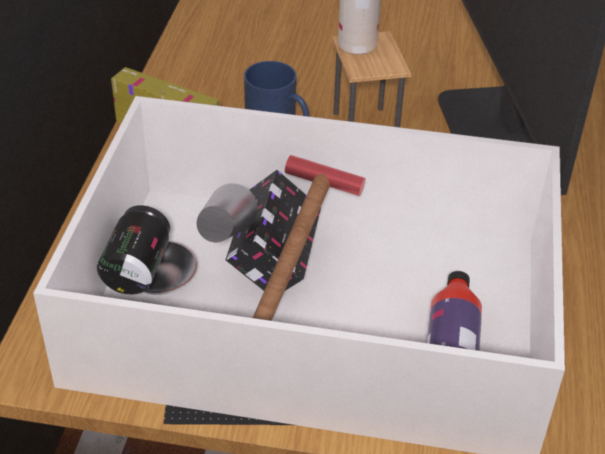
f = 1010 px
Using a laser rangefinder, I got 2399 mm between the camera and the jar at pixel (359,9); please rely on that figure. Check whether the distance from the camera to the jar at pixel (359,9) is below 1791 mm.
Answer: Nope.
